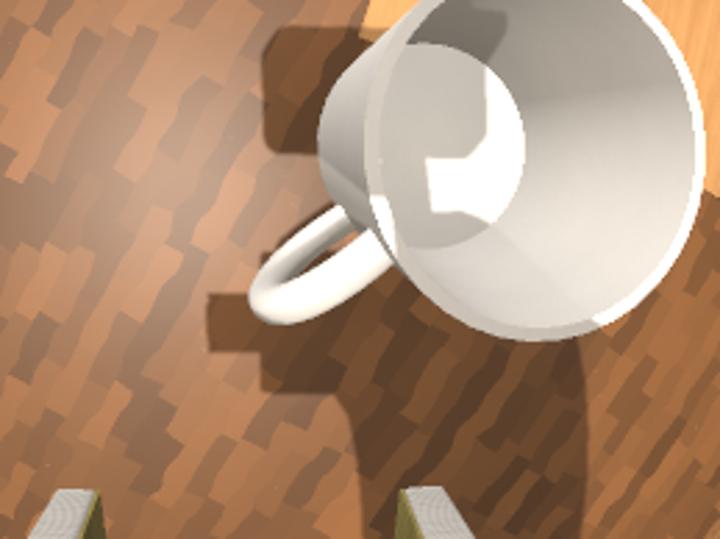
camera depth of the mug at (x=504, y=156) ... 9 inches
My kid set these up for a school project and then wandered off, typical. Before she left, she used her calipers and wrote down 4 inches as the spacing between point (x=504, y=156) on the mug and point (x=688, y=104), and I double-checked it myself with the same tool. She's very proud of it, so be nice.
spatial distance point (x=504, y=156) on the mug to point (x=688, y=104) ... 4 inches
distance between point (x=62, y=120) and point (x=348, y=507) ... 7 inches
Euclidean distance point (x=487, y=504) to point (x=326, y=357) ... 4 inches
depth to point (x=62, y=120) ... 8 inches
